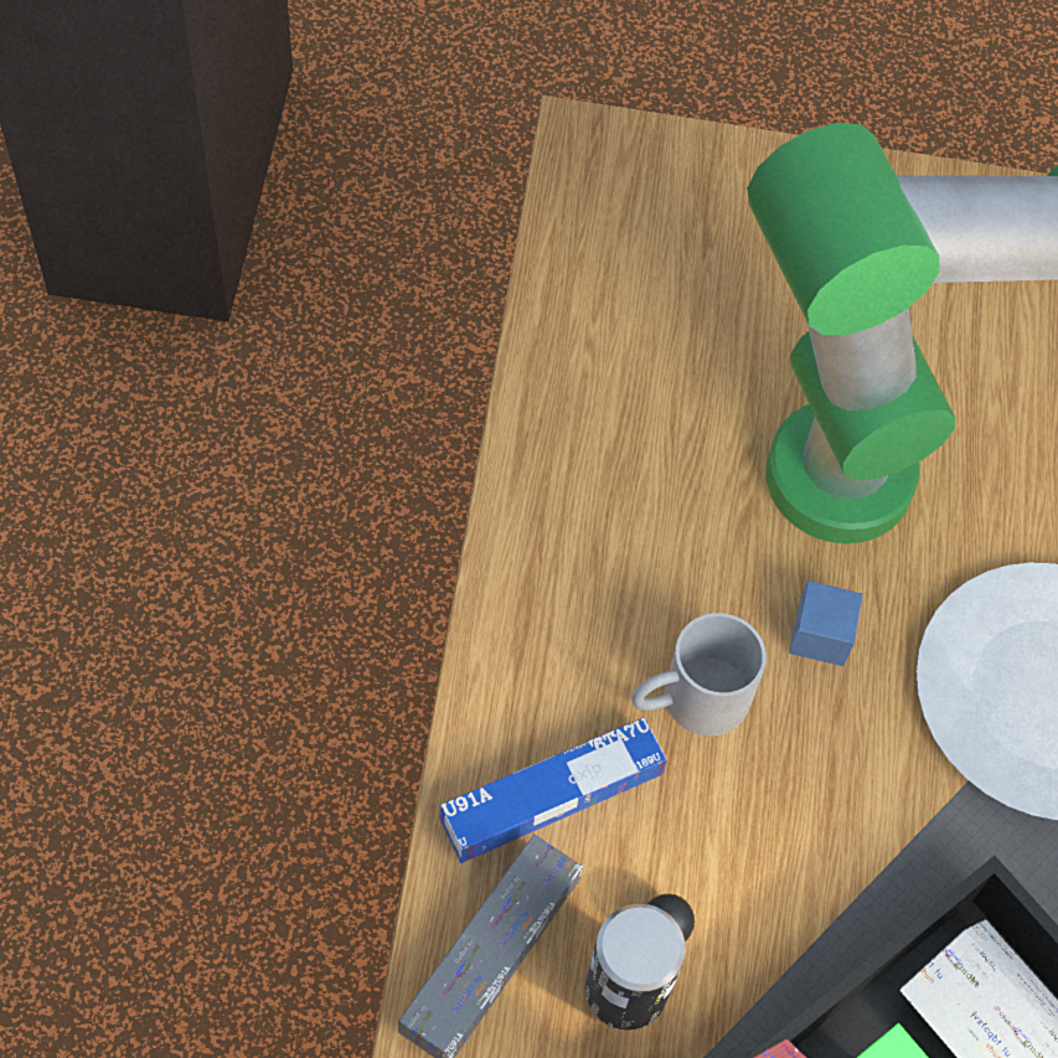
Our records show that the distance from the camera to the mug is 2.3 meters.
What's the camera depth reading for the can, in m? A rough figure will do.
2
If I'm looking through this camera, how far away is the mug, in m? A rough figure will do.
2.3
